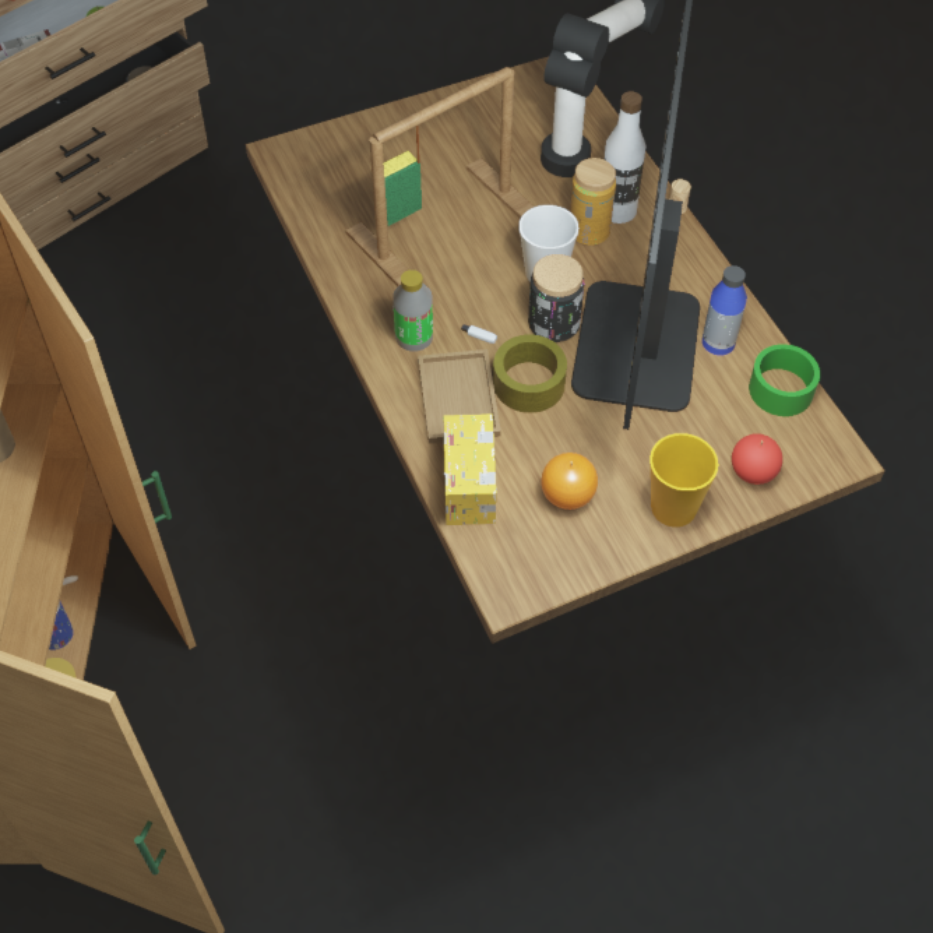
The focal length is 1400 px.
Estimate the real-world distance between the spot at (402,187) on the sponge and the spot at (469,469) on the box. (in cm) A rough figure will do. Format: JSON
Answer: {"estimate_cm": 47}
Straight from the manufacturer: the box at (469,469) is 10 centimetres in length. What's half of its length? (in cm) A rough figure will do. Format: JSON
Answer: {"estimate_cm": 5}
